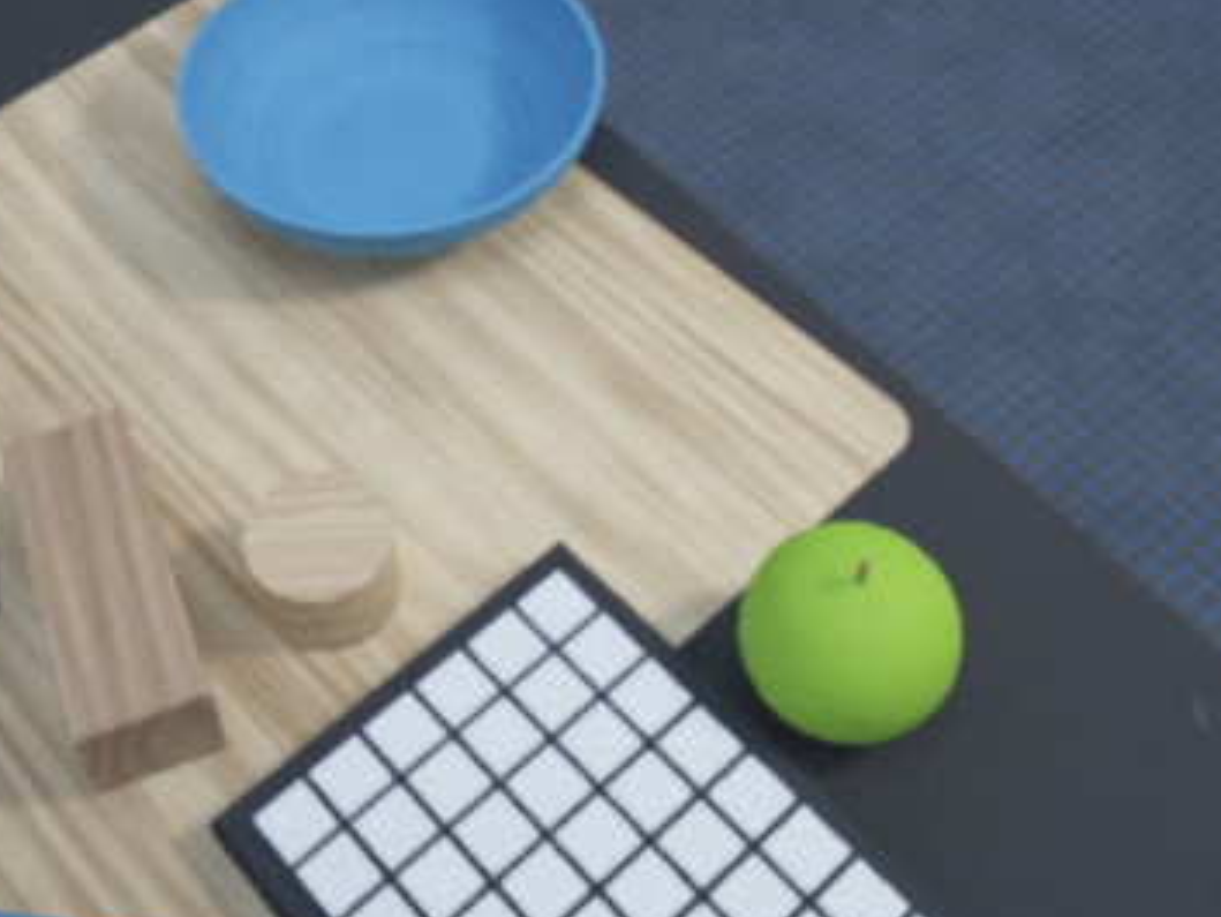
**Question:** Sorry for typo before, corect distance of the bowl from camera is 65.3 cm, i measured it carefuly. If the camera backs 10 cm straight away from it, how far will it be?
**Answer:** It works out to 75.3 cm.

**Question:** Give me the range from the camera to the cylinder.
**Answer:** That's 49.3 cm.

